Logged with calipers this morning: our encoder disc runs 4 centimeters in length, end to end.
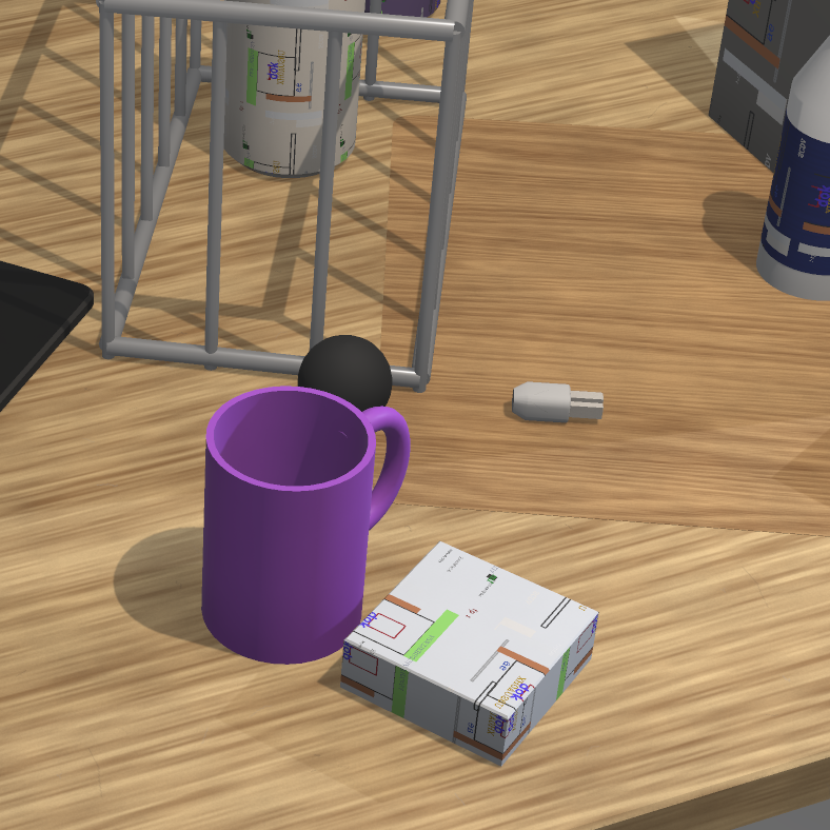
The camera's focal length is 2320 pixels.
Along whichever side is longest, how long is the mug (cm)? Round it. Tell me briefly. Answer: The overall length of the mug works out to 11 centimeters.
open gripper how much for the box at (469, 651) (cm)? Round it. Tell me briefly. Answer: The width across the box at (469, 651) works out to 8 centimeters.
